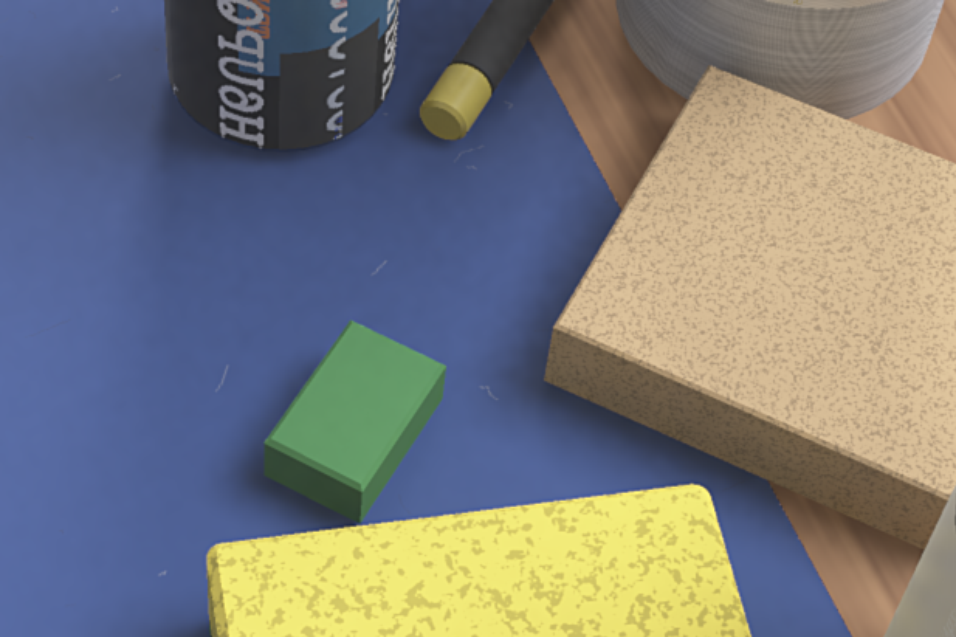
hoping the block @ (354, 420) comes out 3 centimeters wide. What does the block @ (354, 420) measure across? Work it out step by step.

Depth: about 48.4 cm
Endpoints: (304, 387), (405, 454)
Span in pixels = sqrt((405 - 304)^2 + (454 - 387)^2) = 121 px
Focal length: about 2340 px
True span = depth * span in pixels / focal length = 48.4 * 121 / 2340 = 2.5 cm
